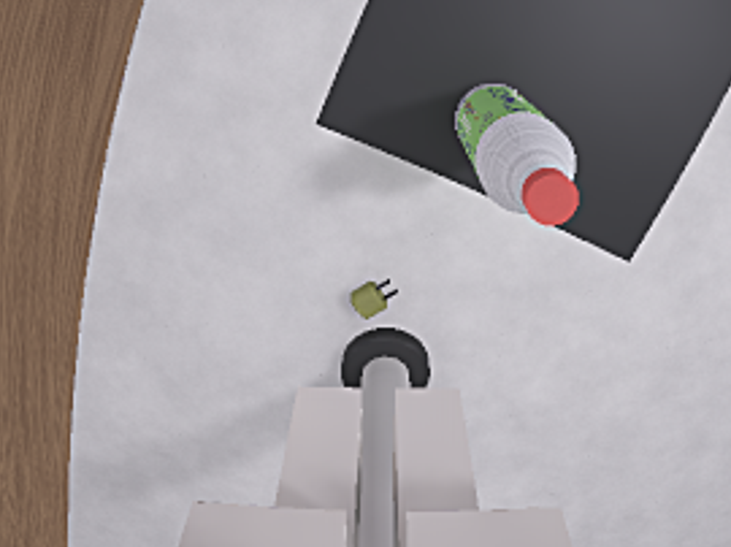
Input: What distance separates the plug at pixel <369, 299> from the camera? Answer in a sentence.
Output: The plug at pixel <369, 299> sits 55cm from the camera.
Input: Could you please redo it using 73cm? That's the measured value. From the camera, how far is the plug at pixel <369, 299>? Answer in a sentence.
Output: Along the camera's viewing axis, the plug at pixel <369, 299> is 73cm out.
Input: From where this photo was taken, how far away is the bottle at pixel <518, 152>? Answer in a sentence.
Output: The camera depth at the bottle at pixel <518, 152> is 45cm.
